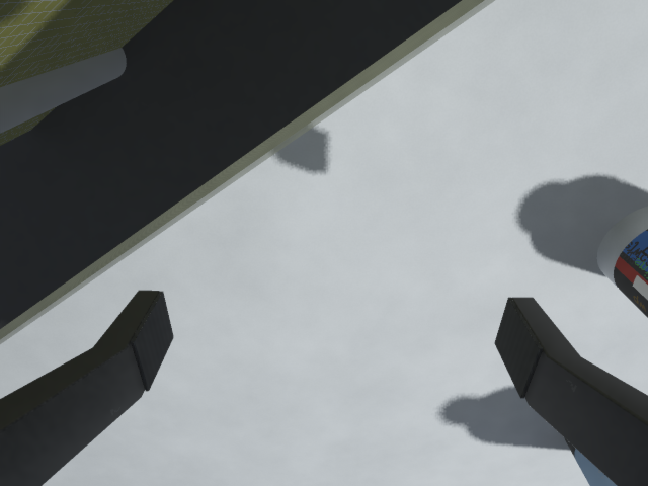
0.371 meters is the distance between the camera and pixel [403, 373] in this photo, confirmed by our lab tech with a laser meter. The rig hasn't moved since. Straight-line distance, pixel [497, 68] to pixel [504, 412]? 0.323 meters
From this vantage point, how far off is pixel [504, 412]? 0.404 meters
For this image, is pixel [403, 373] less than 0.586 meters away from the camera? Yes
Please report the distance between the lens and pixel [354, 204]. 0.28 meters
